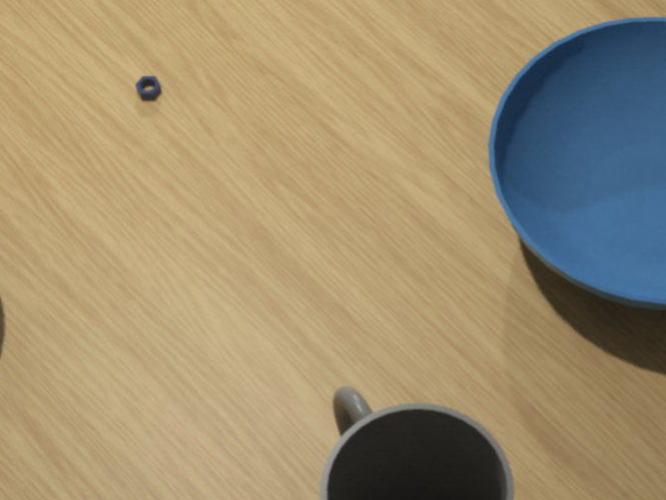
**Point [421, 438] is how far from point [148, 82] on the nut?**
12.5 inches

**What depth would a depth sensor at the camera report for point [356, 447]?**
32.9 inches

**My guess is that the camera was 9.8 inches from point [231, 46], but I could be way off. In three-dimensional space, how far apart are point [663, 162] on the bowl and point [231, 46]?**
10.5 inches

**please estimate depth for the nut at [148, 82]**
41.7 inches

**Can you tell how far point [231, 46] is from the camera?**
42.3 inches

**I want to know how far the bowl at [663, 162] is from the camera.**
39.8 inches

